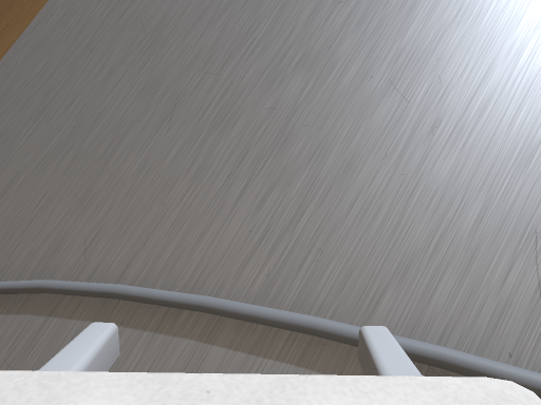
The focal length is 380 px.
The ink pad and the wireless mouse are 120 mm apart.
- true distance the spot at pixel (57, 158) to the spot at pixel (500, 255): 224 mm.
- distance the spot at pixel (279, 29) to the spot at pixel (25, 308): 189 mm.
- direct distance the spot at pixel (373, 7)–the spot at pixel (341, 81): 43 mm.
